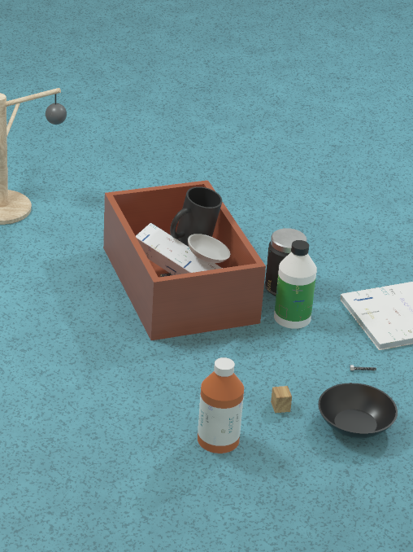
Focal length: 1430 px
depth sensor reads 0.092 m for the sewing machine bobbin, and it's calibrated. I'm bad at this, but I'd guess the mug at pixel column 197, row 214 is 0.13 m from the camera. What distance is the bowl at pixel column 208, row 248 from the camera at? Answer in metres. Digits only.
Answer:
2.53
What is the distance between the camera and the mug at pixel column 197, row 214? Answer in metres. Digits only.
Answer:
2.51
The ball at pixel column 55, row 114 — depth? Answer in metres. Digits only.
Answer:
2.61
